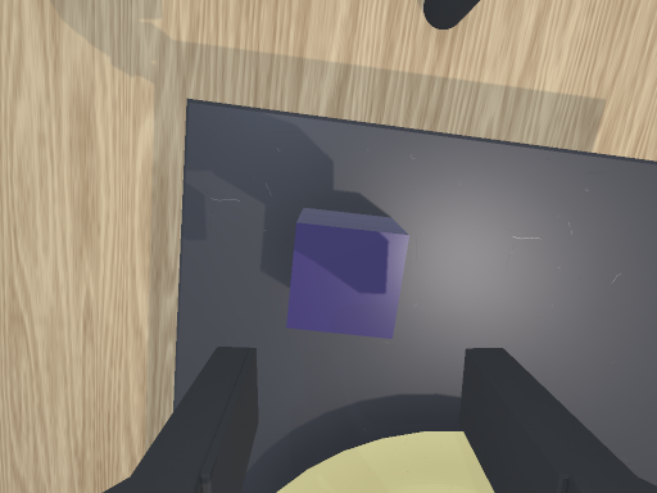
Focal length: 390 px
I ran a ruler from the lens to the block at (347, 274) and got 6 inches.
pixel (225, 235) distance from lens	8 inches.
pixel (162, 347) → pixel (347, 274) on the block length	36 inches.
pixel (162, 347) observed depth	37 inches.
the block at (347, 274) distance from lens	6 inches.
